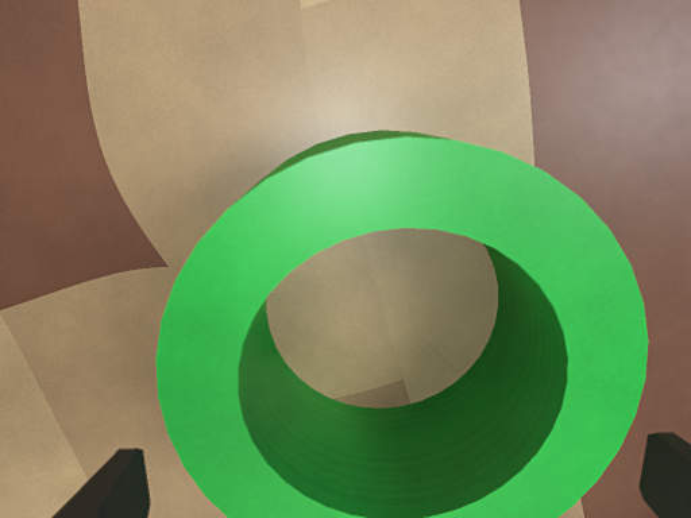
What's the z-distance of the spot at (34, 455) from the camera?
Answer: about 16.8 cm
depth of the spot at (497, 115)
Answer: about 13.8 cm
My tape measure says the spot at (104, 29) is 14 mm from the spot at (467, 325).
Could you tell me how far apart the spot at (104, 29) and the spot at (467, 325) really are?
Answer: It looks closer to 13.9 cm, so I'd double-check that 14 mm.
